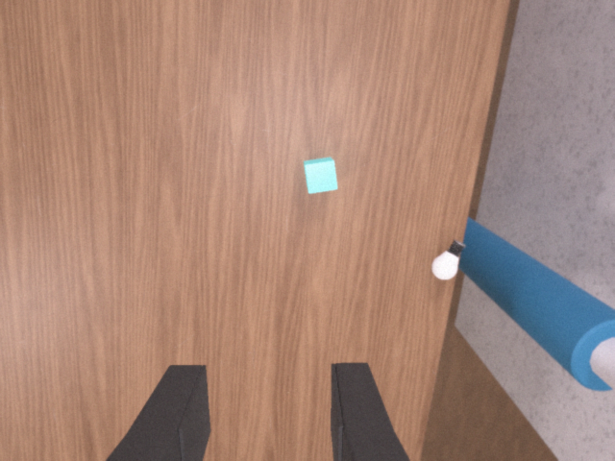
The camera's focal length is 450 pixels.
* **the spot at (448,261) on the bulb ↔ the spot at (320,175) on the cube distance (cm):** 15.6
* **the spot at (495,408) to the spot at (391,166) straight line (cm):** 124.8
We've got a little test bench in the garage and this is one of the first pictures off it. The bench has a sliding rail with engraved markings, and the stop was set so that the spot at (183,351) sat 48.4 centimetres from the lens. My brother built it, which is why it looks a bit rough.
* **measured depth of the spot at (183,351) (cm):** 48.4
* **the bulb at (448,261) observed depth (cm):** 45.1
